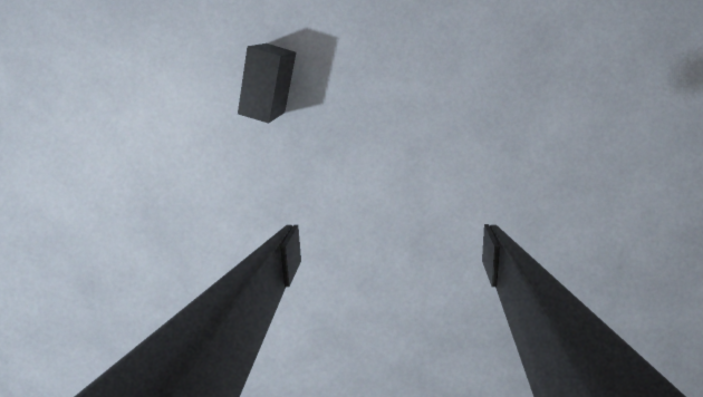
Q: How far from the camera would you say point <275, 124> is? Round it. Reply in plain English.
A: 31 centimeters, roughly.
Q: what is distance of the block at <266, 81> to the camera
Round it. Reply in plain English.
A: Maybe 27 centimeters.
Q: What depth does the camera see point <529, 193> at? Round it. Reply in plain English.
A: The depth is 30 centimeters.
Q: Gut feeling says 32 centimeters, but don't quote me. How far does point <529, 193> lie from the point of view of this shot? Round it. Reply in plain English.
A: 30 centimeters.
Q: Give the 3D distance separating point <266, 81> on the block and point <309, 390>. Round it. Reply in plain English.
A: About 31 centimeters, straight-line.
